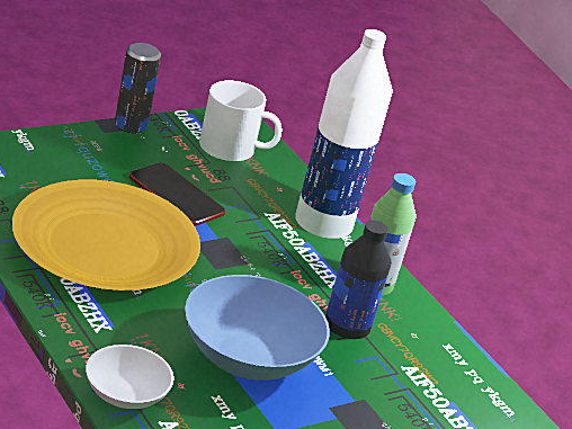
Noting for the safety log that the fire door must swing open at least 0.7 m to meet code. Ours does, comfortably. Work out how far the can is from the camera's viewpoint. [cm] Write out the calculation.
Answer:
Physical size ≈ 13.9 cm
Edges: (130, 132), (145, 45)
Size in the image = √((145 − 130)² + (132 − 45)²) = 88 px
Focal length ≈ 1510 px
Distance from the camera = focal length × physical size / size in the image = 1510 × 13.9 / 88 = 238.5 cm
